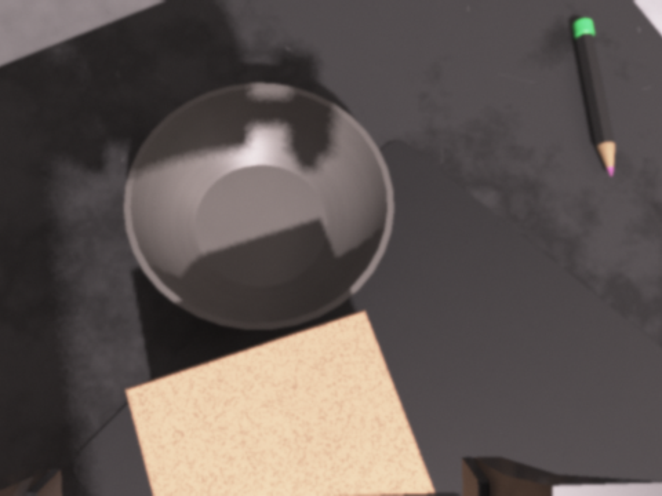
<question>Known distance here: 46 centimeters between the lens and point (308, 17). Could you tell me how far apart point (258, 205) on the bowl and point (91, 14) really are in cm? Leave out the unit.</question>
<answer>101</answer>
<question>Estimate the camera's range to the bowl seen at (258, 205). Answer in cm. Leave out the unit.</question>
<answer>41</answer>
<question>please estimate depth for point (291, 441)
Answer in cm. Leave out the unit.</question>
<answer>28</answer>
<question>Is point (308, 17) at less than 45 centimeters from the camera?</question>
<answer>No</answer>
